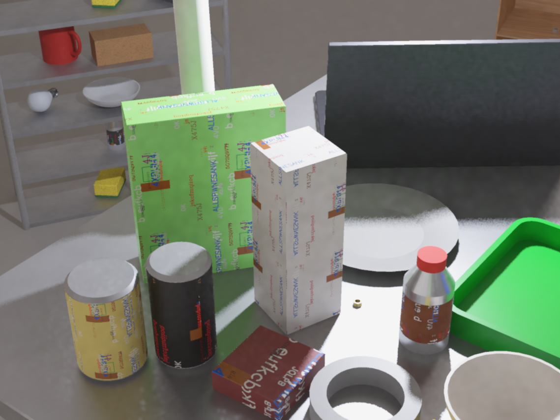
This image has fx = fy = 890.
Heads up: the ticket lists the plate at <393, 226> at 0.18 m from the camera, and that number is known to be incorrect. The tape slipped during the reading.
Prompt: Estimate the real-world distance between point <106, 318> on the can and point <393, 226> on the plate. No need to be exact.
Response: ~0.43 m

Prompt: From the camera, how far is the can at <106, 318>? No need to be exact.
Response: Estimated at 0.87 m.

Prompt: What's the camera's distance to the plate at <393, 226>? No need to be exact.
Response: Its depth is about 1.15 m.

